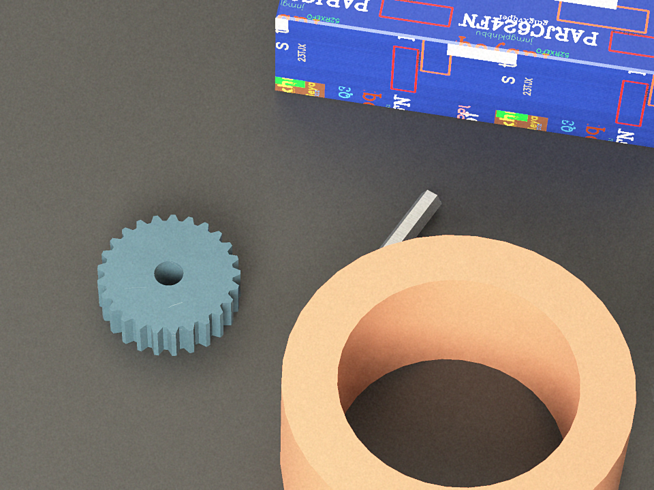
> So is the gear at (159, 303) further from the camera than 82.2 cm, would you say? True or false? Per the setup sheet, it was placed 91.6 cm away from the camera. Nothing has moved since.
true
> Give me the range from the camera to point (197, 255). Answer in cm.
approximately 92.7 cm
